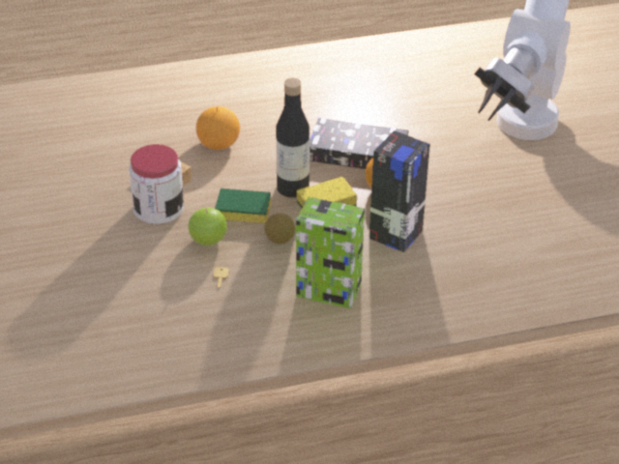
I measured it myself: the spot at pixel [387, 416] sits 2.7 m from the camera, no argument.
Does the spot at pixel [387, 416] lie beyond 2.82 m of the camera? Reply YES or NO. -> NO
